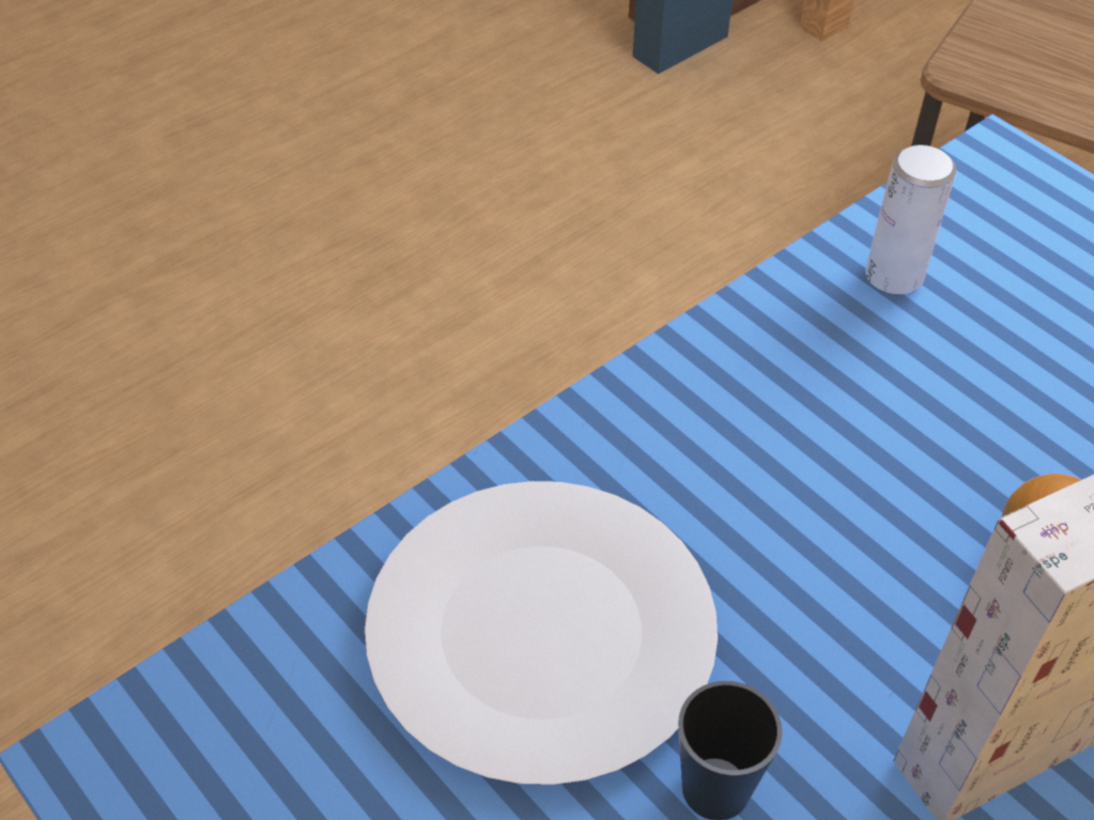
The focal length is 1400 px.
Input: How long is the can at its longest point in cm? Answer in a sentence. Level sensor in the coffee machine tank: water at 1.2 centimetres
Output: It's about 13.6 cm long.
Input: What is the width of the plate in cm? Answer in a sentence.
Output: It measures about 25.5 cm.
